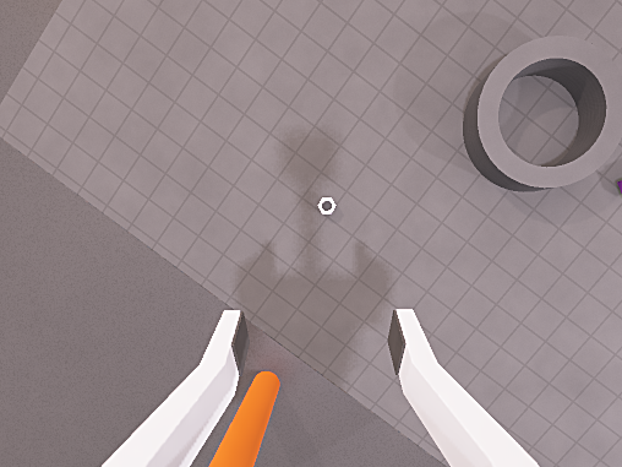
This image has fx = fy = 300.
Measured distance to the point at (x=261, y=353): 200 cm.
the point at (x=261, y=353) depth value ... 200 cm
